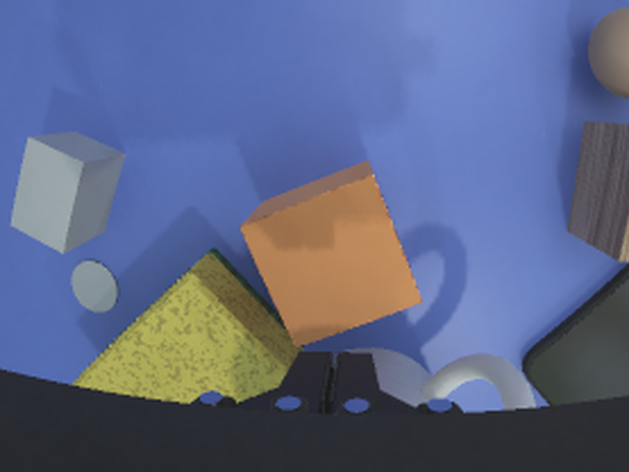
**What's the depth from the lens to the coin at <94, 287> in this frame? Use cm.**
Close to 20.9 cm.

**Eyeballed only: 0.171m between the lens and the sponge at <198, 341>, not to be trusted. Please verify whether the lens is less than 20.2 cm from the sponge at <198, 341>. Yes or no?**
yes

